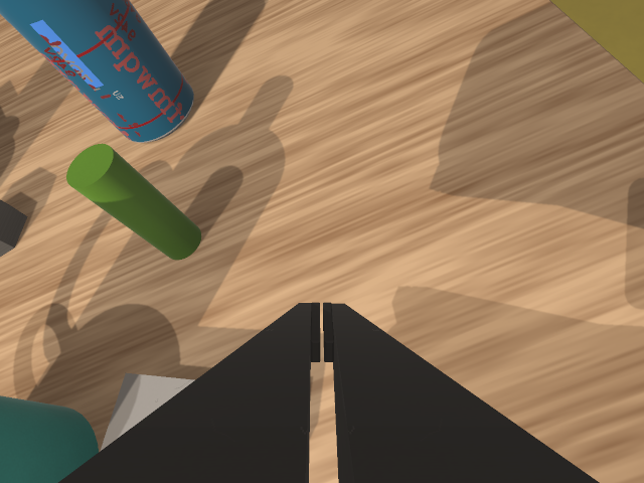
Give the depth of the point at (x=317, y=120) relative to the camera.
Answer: roughly 23.6 cm
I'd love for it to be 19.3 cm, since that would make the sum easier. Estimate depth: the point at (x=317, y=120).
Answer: roughly 23.6 cm
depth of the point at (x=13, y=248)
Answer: roughly 26.1 cm
